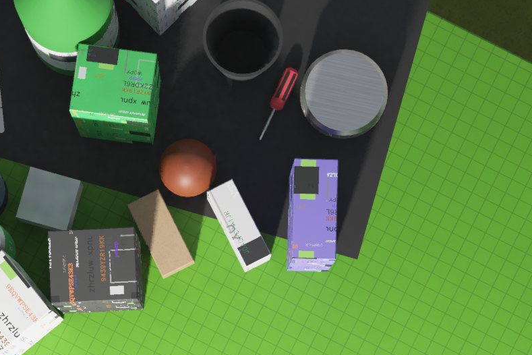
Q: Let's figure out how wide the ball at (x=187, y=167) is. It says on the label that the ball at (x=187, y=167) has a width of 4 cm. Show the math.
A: Real span ≈ 4.0 cm (given)
So the width is 4.0 cm.
